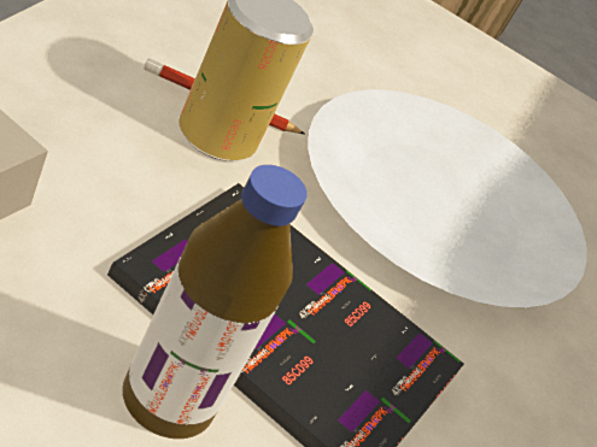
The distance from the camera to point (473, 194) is 895 mm.
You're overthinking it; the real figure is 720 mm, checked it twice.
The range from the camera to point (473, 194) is 720 mm.
